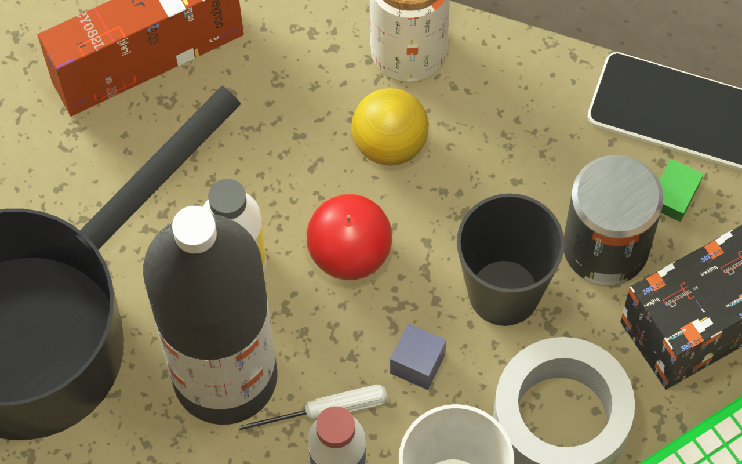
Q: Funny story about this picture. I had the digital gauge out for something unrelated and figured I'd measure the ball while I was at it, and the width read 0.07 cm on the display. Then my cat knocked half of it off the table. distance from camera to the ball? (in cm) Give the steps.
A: 0.07 cm can't be right, so I'll go by the picture.
Physical size ≈ 6.6 cm
Opposite edges: (351, 127), (428, 127)
Size in the image = 428 - 351 = 77 px
Focal length ≈ 2170 px
Depth = focal length * physical size / size in the image = 2170 * 6.6 / 77 = 186.0 cm
